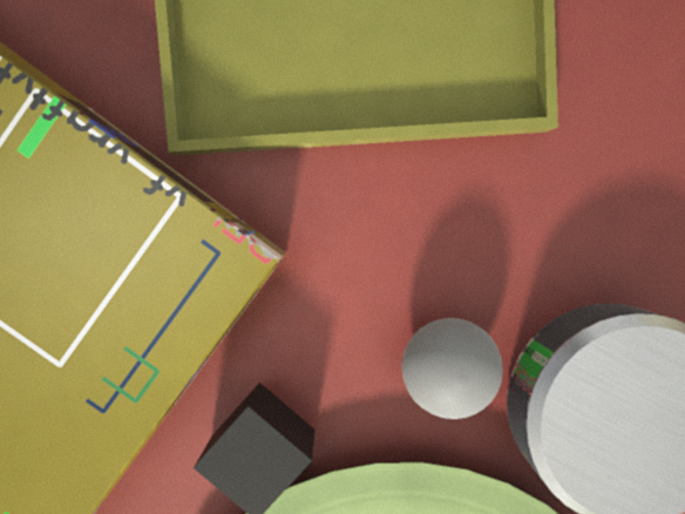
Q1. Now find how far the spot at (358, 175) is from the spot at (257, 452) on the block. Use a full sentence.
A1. The vector from the spot at (257, 452) on the block to the spot at (358, 175) has a length of 11.9 cm.

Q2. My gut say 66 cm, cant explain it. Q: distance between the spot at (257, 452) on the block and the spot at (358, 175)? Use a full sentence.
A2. As the crow flies, the spot at (257, 452) on the block to the spot at (358, 175) is 11.9 cm.

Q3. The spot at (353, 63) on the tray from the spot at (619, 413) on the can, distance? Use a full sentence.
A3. The direct distance between the spot at (353, 63) on the tray and the spot at (619, 413) on the can works out to 17.3 cm.

